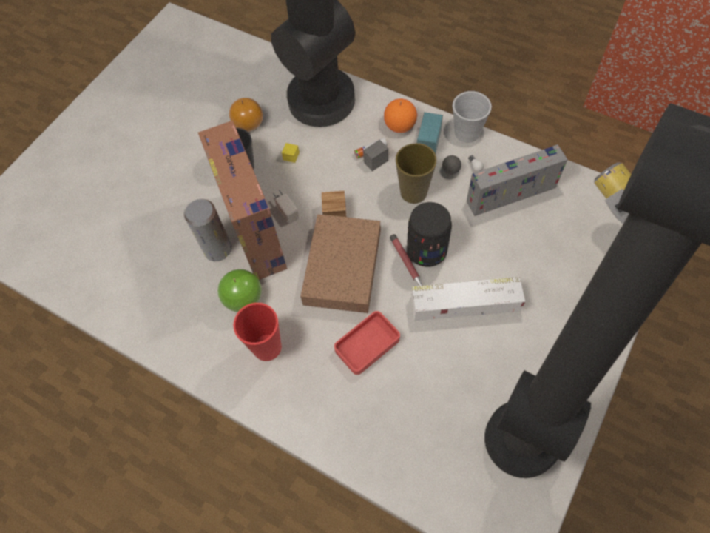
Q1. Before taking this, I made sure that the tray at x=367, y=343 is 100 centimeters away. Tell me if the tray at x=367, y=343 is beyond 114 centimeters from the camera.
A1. No.

